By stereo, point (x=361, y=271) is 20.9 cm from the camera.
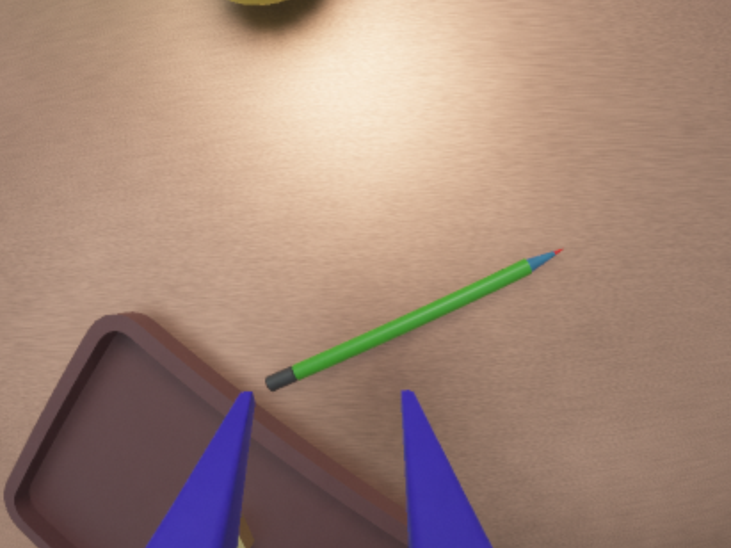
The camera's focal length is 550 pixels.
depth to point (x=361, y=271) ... 20.9 cm
